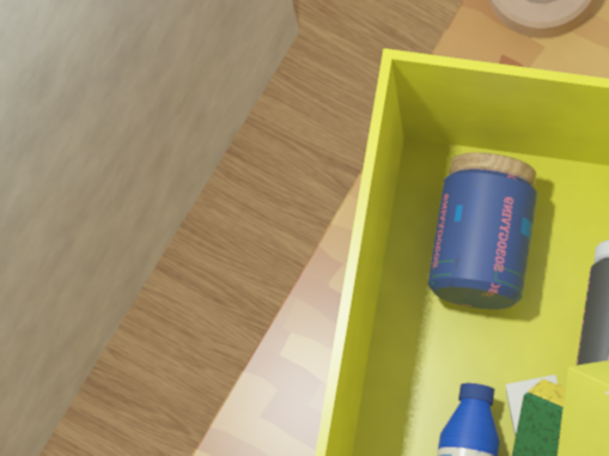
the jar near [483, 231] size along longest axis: 13 cm
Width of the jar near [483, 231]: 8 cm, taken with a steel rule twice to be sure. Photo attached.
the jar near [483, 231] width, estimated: 8 cm
